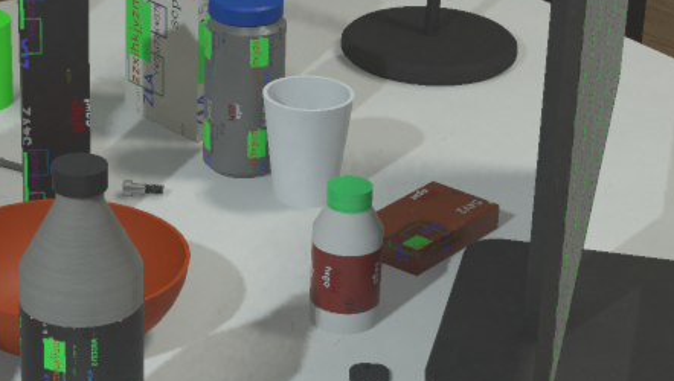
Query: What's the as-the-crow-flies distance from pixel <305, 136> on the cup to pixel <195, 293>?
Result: 0.16 m.
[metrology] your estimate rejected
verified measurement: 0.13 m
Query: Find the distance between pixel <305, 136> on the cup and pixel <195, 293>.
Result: 0.13 m.
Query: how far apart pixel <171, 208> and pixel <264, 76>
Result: 0.1 m.
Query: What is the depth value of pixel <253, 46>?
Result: 1.25 m.
